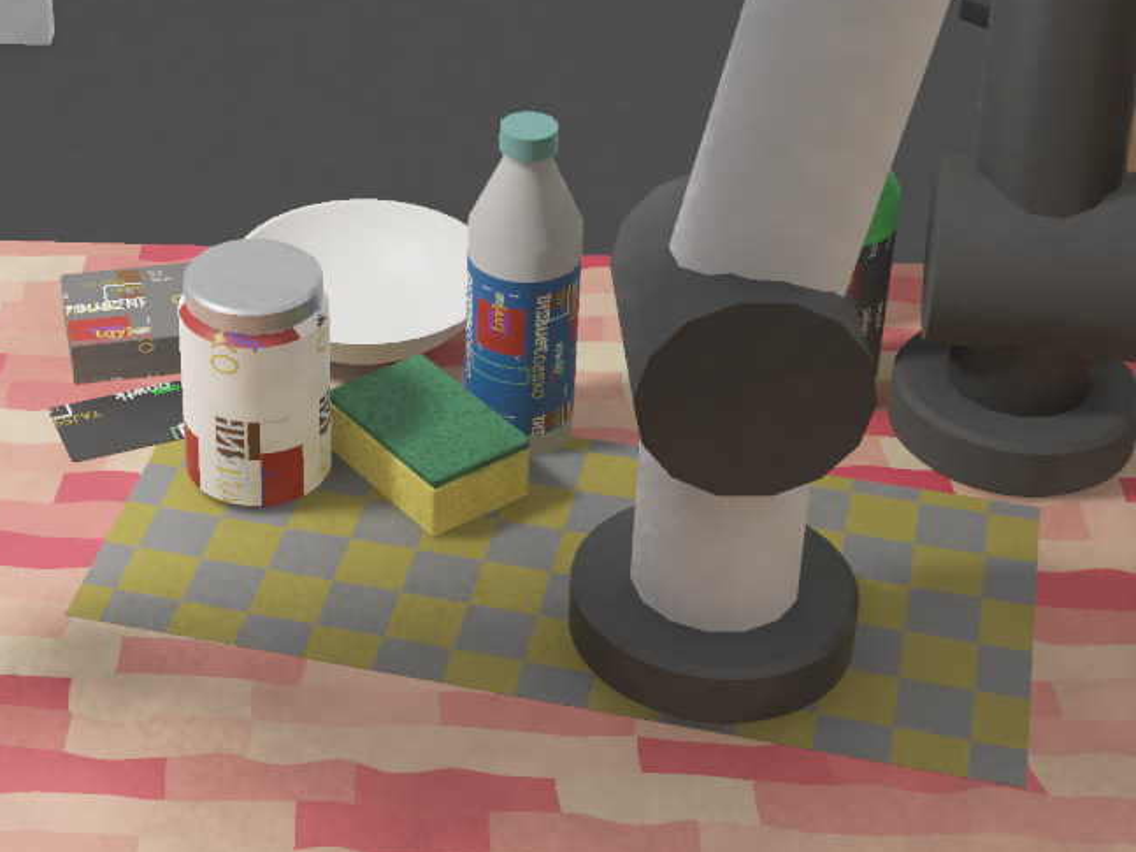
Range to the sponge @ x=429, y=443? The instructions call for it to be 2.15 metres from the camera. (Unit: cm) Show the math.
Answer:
Physical span ≈ 10.6 cm
Edges: (356, 380), (501, 505)
Span in pixels = sqrt((501 - 356)^2 + (505 - 380)^2) = 191 px
Focal length ≈ 2500 px
Distance from the camera = focal length * physical span / span in pixels = 2500 * 10.6 / 191 = 138.7 cm
